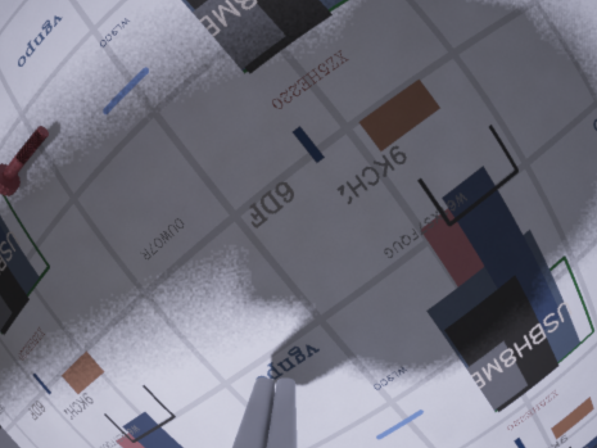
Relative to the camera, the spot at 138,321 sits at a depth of 13.4 centimetres.
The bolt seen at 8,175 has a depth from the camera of 11.8 centimetres.
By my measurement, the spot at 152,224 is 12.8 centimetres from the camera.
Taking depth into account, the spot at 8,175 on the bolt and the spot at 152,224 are 6.9 centimetres apart.
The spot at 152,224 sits 12.8 centimetres from the camera.
